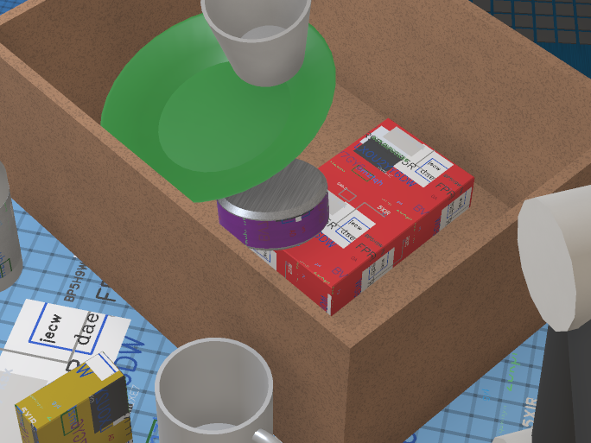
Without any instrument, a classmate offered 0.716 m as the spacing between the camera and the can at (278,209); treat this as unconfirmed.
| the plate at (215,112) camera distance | 1.202 m |
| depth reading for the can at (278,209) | 1.125 m |
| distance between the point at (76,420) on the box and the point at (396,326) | 0.228 m |
